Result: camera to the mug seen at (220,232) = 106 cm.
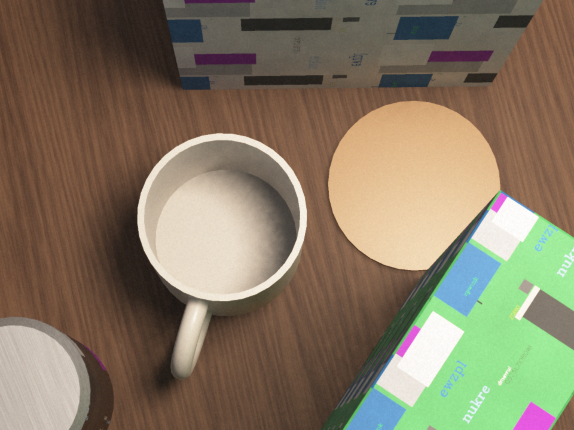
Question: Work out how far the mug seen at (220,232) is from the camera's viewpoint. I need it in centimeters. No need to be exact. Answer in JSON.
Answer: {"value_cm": 106}

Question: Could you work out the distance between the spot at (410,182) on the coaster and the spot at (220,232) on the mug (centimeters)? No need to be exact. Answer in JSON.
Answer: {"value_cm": 13}

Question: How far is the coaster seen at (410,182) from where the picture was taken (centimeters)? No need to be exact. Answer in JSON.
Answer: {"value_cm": 107}

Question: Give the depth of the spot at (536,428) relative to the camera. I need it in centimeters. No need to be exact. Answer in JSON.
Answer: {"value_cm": 69}

